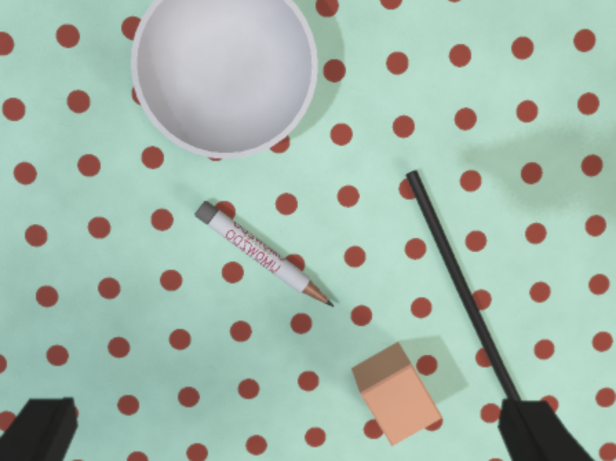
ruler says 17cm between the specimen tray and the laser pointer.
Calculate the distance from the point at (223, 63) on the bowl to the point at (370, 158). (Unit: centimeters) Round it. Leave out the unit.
9
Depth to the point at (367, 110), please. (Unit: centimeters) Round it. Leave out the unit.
34
